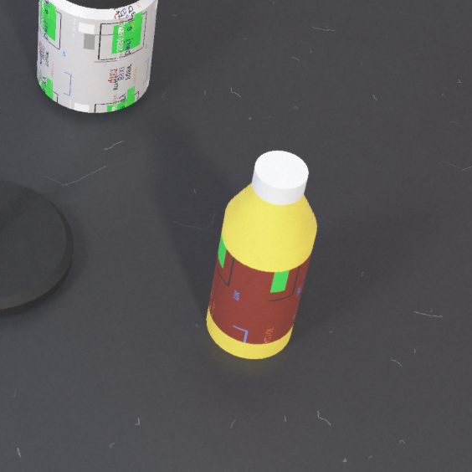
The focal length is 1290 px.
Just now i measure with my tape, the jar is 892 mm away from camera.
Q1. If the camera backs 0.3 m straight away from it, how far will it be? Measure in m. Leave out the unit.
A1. 1.192

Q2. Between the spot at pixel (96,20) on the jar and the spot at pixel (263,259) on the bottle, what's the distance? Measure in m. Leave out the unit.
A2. 0.231

